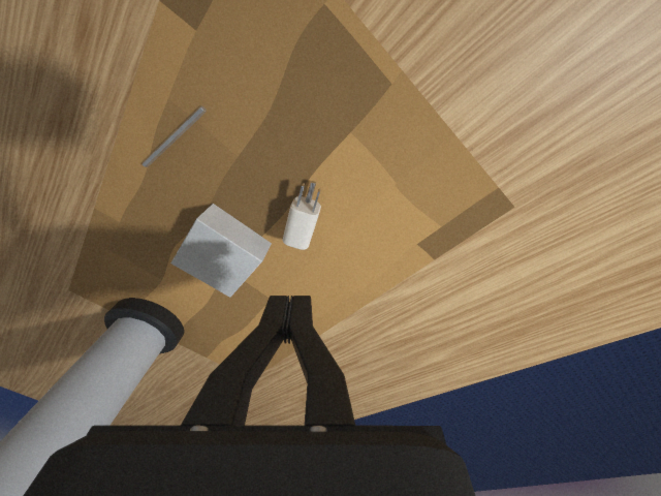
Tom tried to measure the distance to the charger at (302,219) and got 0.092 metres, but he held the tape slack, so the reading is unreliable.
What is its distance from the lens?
Approximately 0.196 metres
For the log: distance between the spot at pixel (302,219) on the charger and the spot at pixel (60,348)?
Approximately 0.492 metres
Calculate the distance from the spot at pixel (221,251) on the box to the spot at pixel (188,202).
Approximately 0.056 metres
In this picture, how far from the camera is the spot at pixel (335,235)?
Approximately 0.234 metres
